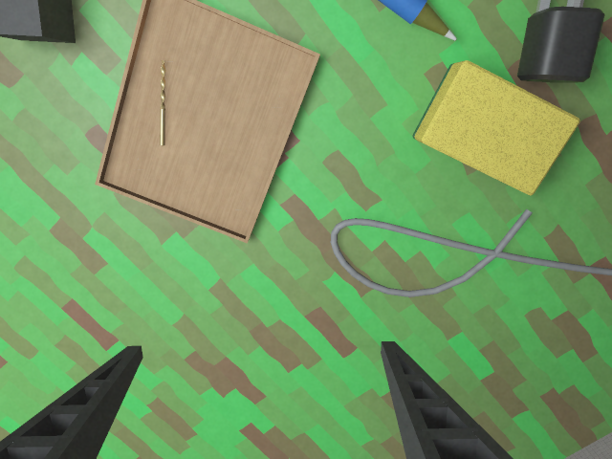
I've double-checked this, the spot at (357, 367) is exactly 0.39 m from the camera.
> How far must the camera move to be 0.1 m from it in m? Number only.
0.29
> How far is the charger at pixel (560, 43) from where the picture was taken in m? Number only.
0.271
